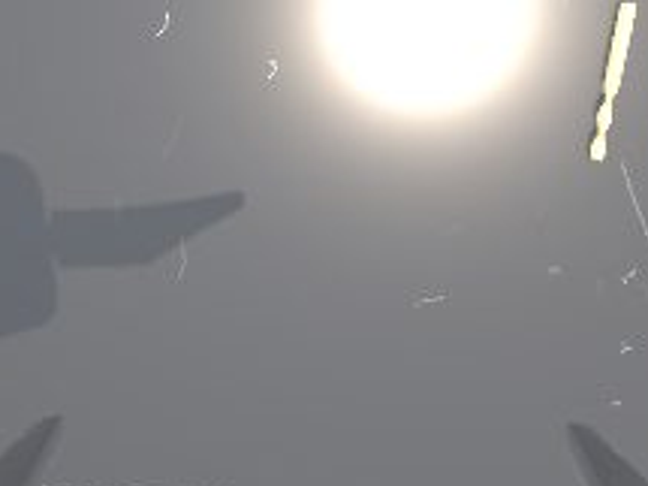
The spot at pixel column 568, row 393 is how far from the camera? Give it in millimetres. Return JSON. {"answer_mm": 299}
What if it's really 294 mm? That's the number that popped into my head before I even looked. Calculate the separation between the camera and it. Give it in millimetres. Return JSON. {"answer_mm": 299}
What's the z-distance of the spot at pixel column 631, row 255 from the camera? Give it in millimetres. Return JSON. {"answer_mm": 276}
